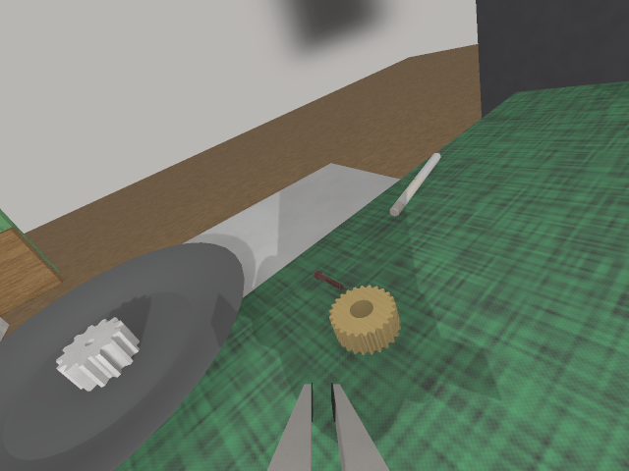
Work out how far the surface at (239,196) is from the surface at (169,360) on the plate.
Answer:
approximately 223cm
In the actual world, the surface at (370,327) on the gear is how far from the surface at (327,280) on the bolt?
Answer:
approximately 7cm
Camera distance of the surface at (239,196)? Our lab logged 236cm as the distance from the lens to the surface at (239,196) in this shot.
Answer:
236cm
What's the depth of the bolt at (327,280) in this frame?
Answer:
approximately 23cm
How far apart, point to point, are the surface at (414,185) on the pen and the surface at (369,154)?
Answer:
approximately 202cm
